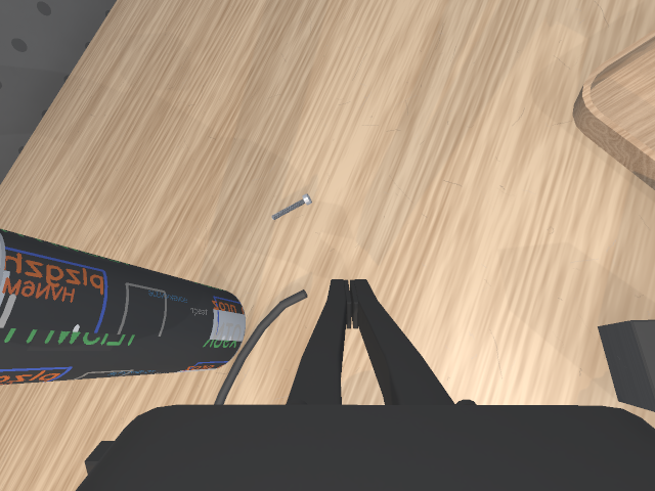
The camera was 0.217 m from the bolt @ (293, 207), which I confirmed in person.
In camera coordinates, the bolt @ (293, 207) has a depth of 0.217 m.
